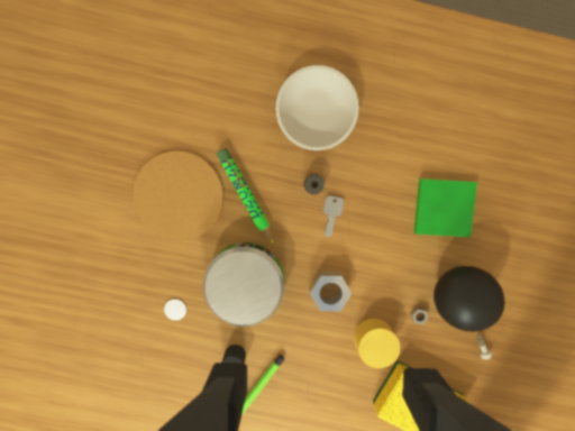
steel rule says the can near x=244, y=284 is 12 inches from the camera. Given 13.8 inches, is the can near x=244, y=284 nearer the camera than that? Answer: yes
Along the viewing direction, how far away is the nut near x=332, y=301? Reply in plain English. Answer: 12.8 inches from the camera.
